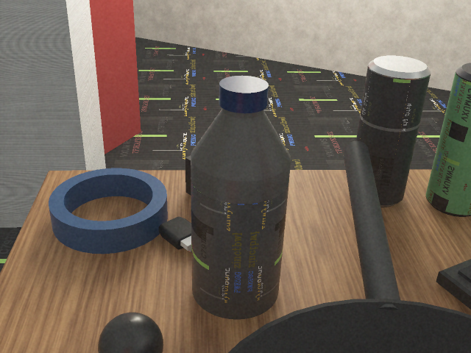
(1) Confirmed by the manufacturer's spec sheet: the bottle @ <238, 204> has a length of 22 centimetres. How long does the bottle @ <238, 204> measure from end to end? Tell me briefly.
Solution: 22 centimetres end to end.
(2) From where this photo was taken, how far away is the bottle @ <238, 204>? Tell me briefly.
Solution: 44 centimetres from the camera.
